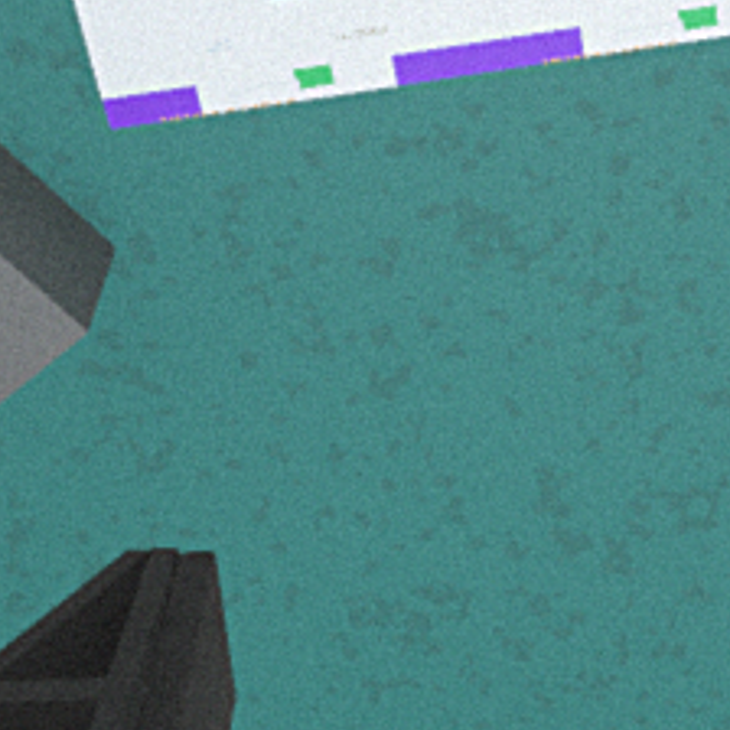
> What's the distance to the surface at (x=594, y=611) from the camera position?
Approx. 42.9 centimetres
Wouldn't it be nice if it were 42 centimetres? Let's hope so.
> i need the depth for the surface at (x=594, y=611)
Approx. 42.9 centimetres
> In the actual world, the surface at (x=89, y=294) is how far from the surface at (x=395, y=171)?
Approx. 6.5 centimetres
